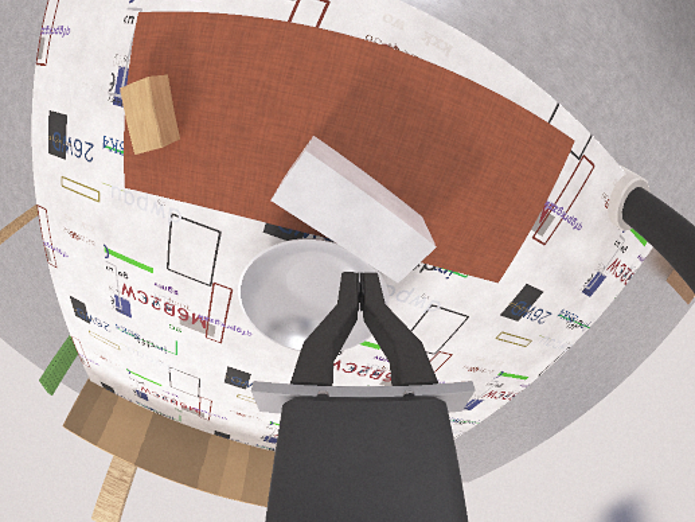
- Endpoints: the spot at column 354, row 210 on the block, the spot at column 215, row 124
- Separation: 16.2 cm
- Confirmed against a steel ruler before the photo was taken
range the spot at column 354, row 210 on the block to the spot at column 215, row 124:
16.2 cm
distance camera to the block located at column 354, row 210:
24.2 cm
